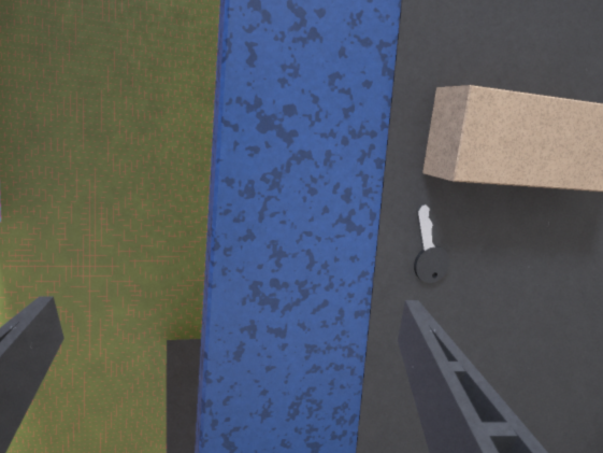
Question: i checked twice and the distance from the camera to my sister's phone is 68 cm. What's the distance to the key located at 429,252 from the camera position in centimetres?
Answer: 28.4

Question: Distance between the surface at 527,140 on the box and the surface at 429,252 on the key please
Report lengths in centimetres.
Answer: 8.6

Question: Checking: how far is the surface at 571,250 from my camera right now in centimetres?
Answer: 32.1

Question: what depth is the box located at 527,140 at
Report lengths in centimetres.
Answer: 24.9

